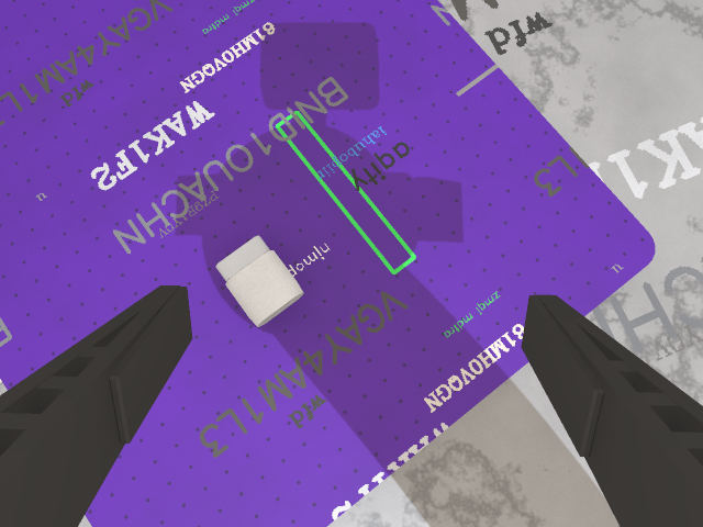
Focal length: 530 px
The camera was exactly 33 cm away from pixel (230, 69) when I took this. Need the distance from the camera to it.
33 cm from the camera.
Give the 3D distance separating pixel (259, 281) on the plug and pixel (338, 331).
5.2 cm
